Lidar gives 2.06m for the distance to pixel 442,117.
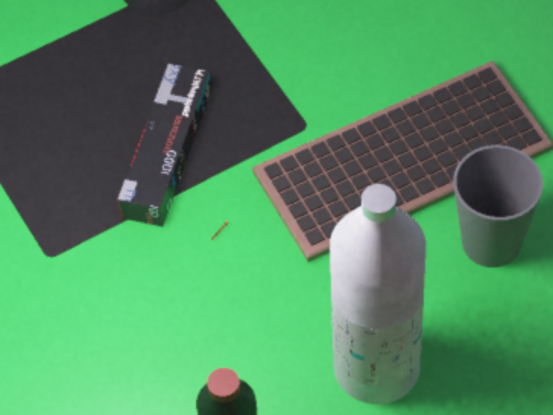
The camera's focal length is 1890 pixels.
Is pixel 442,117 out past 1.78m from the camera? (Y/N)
Y.
